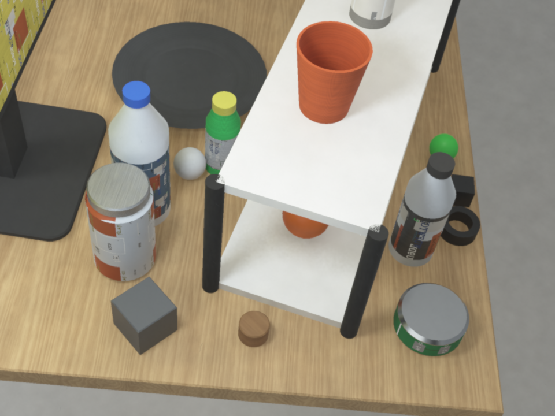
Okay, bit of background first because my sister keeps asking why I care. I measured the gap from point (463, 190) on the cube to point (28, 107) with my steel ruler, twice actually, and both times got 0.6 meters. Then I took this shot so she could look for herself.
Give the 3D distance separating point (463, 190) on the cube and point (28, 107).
0.6 meters.
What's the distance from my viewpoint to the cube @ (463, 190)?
1.12 meters.
